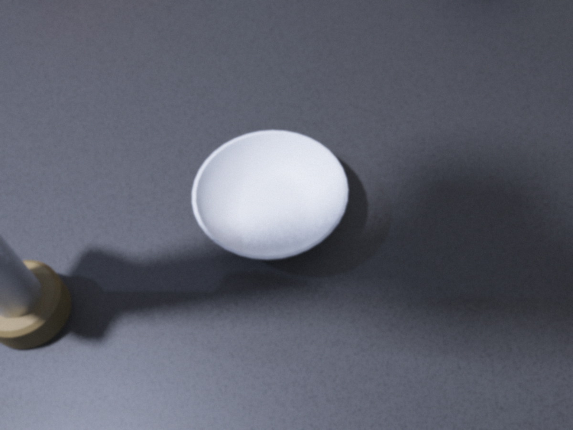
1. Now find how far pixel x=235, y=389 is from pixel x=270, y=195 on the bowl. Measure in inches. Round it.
8 in
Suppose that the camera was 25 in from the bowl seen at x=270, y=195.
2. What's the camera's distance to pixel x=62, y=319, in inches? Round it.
22 in
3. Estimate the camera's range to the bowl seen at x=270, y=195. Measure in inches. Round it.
25 in
